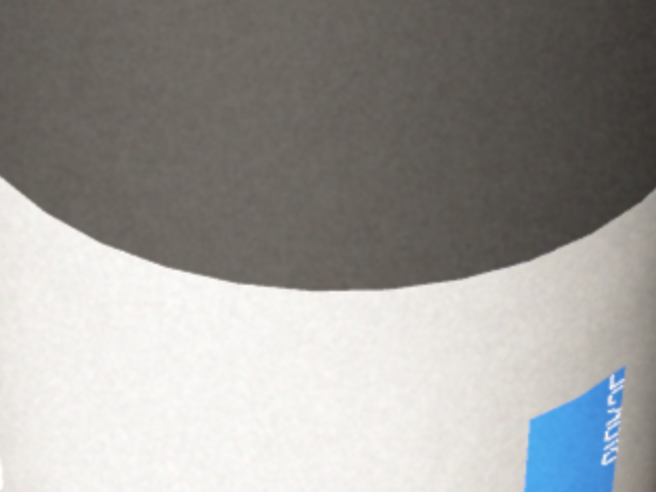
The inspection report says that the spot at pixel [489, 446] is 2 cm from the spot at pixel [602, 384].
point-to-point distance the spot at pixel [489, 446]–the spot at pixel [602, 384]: 2 cm
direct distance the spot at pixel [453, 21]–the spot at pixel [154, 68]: 3.9 cm
